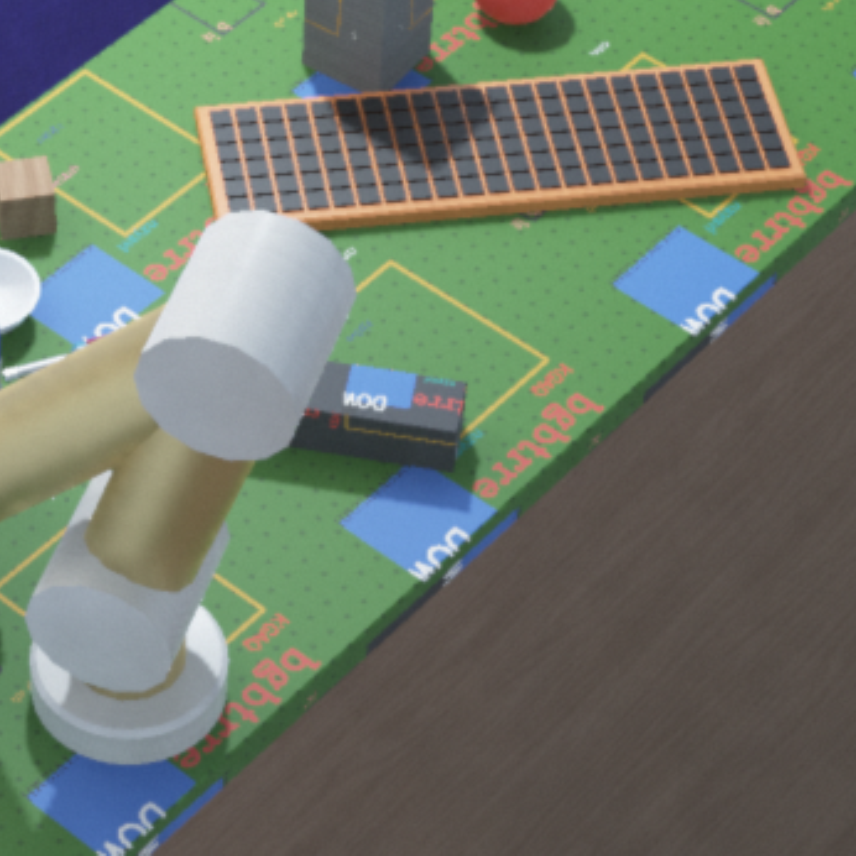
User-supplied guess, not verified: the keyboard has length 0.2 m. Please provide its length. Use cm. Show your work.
Depth ≈ 250.3 cm
Endpoints: (205, 173), (784, 123)
Size in pixels = √((784 − 205)² + (173 − 123)²) = 581 px
Focal length ≈ 3400 px
Physical size = depth × size in pixels ÷ focal length = 250.3 × 581 ÷ 3400 = 42.8 cm
